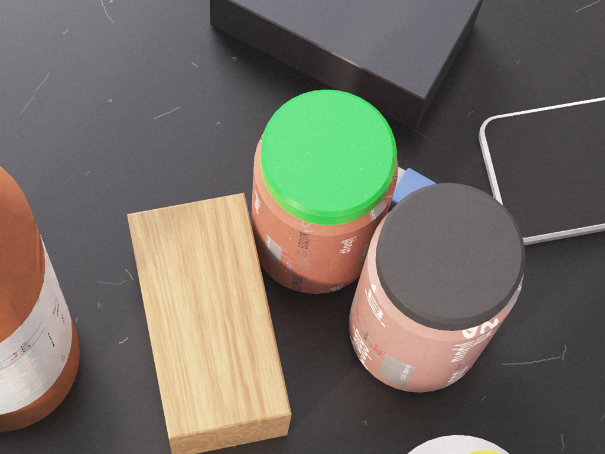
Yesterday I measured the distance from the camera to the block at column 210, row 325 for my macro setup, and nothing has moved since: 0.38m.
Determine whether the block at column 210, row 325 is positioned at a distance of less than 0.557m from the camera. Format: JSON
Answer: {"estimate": true}
